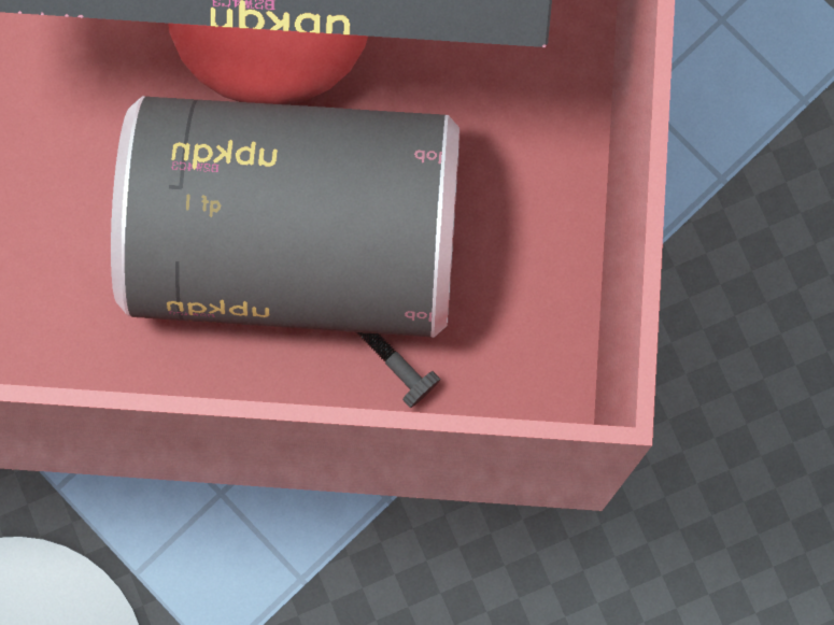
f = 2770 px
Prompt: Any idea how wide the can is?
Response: around 2.9 in

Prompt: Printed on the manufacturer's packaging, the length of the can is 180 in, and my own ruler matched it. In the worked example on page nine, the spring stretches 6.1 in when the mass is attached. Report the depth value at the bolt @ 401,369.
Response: around 37 in

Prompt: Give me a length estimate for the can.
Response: Roughly 4.3 in. The 180 in figure must have the wrong number or unit.

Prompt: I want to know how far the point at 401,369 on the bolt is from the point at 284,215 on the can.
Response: around 3.3 in

